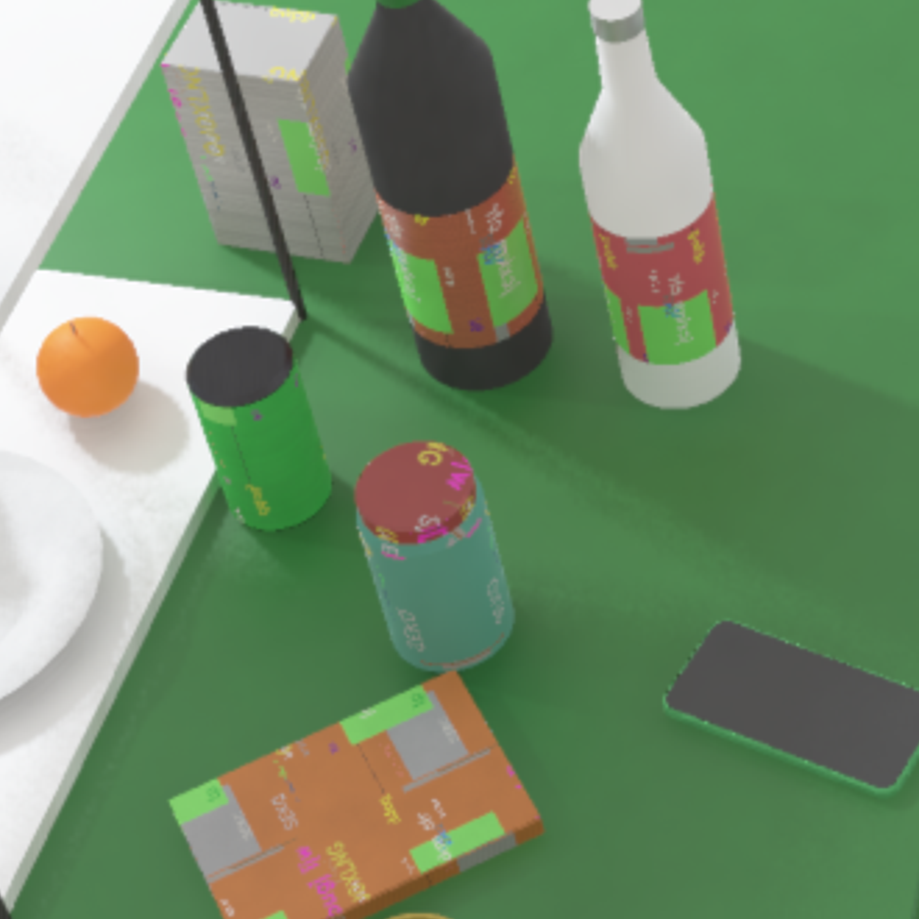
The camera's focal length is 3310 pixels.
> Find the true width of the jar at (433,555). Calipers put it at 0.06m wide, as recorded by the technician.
0.06m.
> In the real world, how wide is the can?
0.05m.
